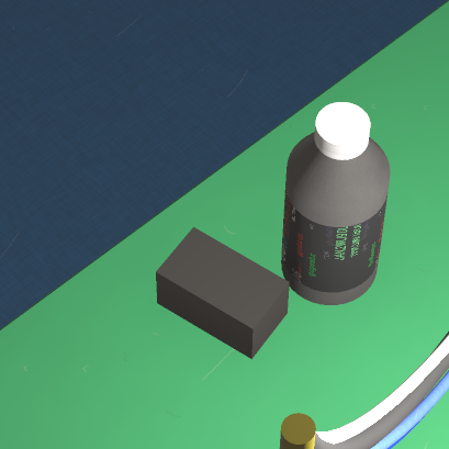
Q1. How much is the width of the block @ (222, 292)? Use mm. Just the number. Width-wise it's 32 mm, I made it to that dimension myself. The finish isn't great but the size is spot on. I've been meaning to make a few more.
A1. 32

